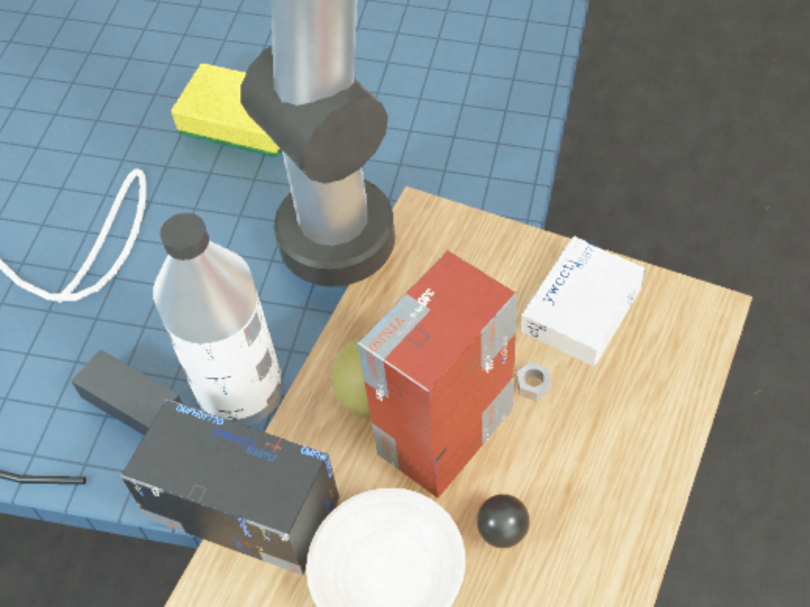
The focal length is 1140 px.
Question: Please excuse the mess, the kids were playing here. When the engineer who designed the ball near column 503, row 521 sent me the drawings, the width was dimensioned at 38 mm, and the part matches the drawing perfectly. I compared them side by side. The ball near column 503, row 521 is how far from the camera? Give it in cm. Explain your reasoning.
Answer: True size ≈ 3.8 cm, as given
Edge pixels: (477, 527), (527, 515)
Size in pixels = √((527 - 477)² + (527 - 515)²) = 51 px
Distance from the camera = focal length × true size / size in pixels = 1140 × 3.8 / 51 = 84.9 cm
